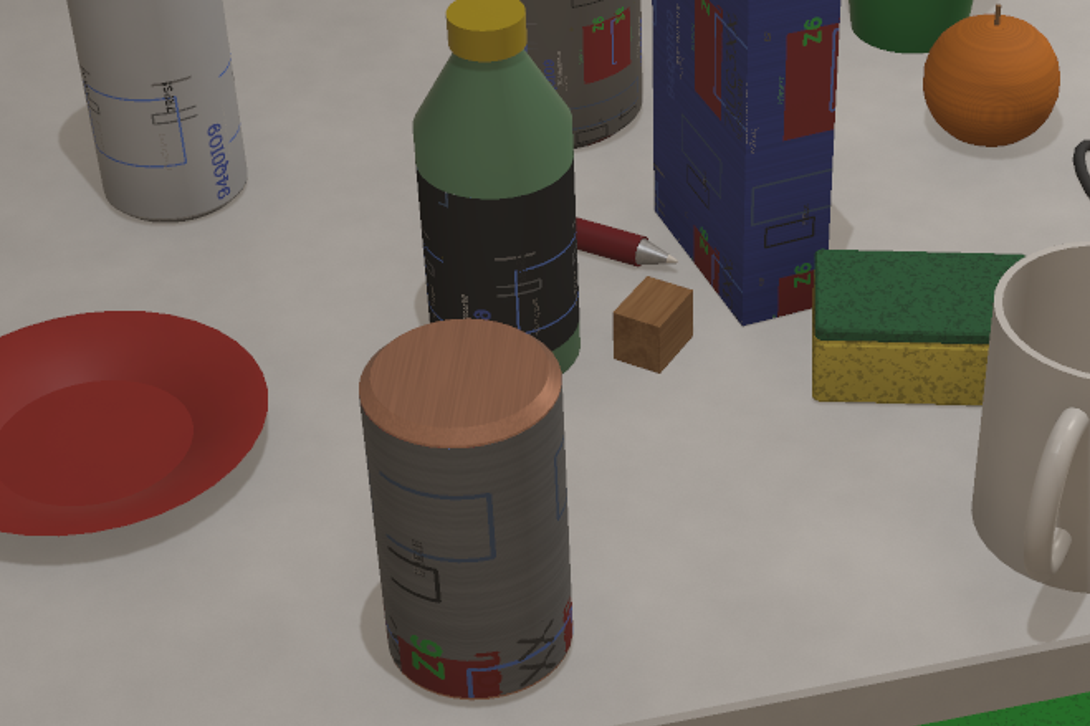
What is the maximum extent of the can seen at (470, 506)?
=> about 0.132 m
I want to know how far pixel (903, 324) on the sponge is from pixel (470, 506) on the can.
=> about 0.238 m
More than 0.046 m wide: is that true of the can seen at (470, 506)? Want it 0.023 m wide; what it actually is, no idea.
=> yes
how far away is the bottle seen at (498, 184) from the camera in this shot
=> about 0.836 m
